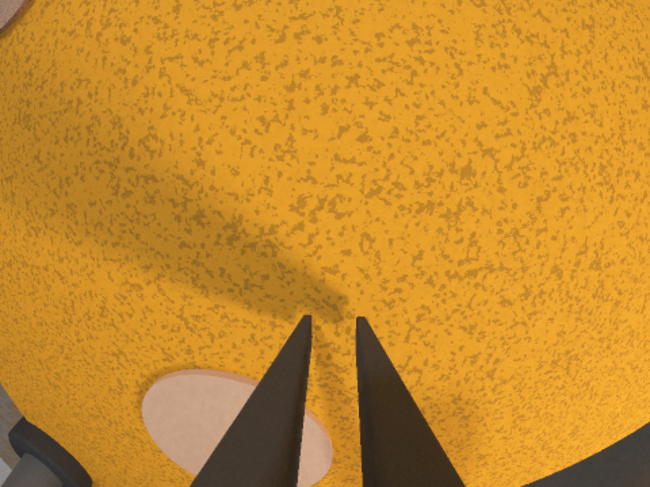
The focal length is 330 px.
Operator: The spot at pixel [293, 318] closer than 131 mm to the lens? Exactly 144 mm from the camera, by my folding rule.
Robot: No
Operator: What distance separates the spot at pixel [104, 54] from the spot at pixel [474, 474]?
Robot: 334 mm
